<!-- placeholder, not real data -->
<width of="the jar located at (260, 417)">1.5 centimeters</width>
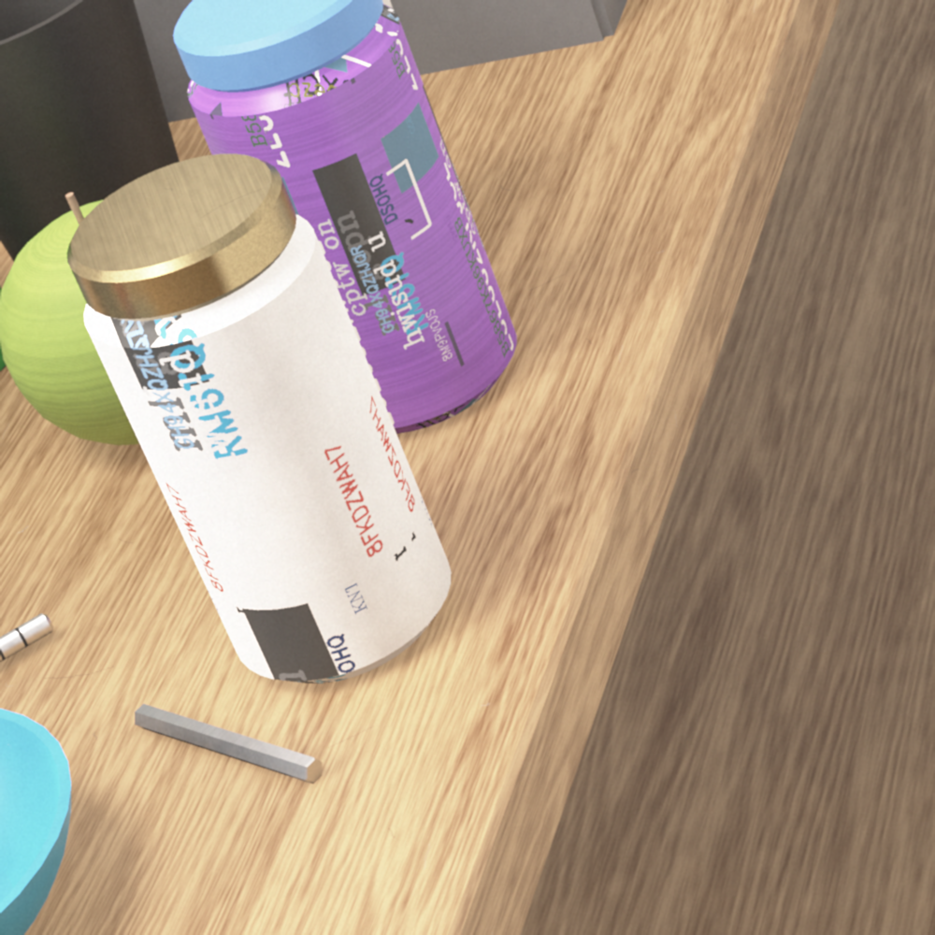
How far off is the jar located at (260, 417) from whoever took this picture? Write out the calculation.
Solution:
True size ~ 6.2 cm
Endpoints: (150, 466), (371, 375)
Size in the image = sqrt((371 - 150)**2 + (466 - 375)**2) = 239 px
Focal length ~ 2980 px
Distance = focal length * true size / size in the image = 2980 * 6.2 / 239 = 77.3 cm
